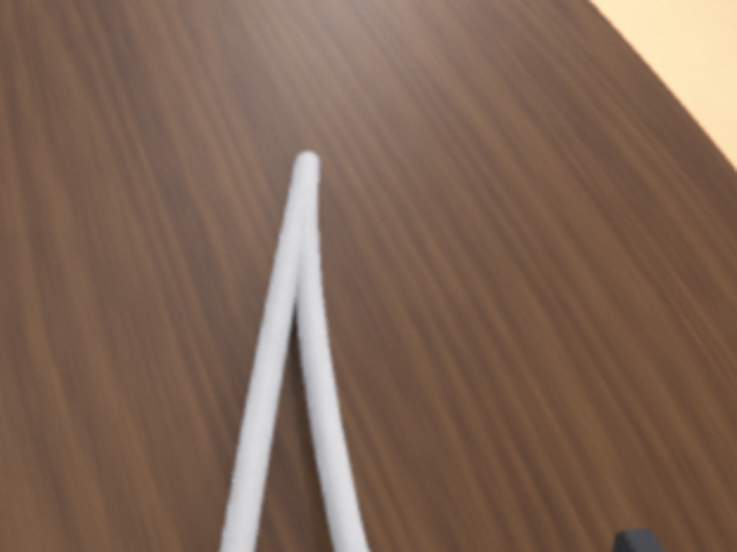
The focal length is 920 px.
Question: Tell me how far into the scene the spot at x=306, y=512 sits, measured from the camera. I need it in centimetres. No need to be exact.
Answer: approximately 17 cm

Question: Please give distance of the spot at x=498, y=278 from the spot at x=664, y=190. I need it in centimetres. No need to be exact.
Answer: approximately 8 cm

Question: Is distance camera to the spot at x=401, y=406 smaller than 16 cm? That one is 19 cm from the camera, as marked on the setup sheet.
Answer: no

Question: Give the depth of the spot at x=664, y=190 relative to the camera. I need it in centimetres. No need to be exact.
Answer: approximately 27 cm

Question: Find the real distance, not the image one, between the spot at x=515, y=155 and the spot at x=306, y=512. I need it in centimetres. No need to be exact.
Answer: approximately 13 cm

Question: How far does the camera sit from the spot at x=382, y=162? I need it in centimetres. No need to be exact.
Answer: approximately 24 cm

